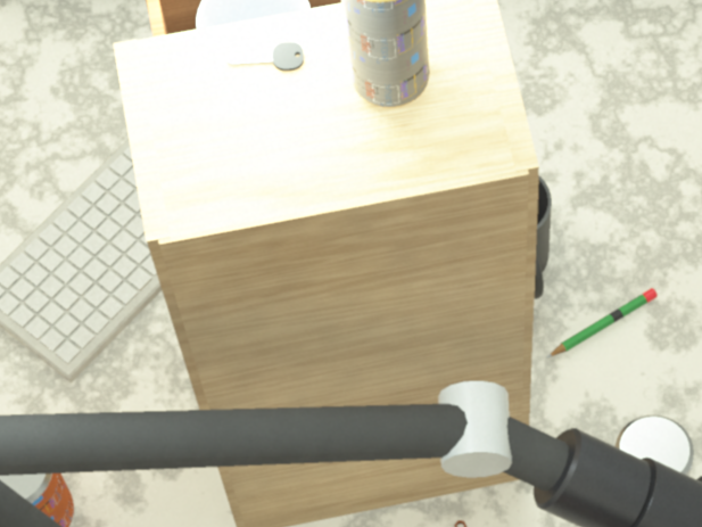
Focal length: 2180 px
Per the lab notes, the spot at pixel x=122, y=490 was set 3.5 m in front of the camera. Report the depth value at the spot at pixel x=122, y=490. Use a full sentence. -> The distance from the camera to the spot at pixel x=122, y=490 is 3.5 m.
